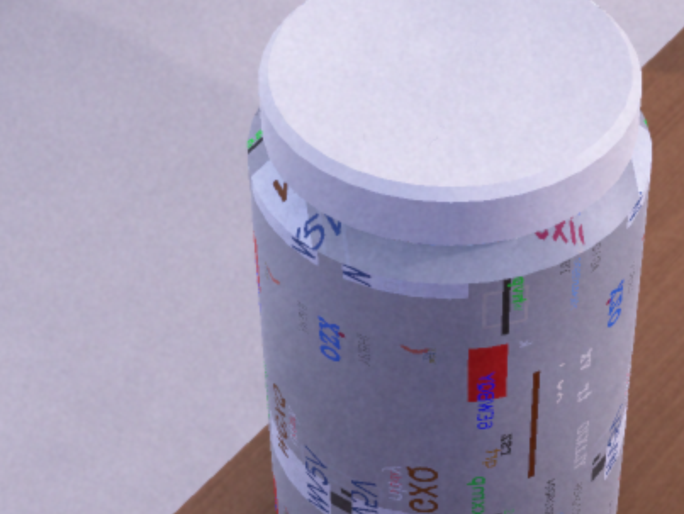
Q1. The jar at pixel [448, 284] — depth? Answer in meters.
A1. 0.381

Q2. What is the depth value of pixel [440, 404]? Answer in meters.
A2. 0.405

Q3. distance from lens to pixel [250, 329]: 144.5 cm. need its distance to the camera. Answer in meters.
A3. 1.445

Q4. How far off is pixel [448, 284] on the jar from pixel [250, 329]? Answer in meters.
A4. 1.079

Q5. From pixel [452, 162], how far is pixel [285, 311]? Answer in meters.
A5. 0.054

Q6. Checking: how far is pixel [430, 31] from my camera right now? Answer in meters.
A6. 0.394

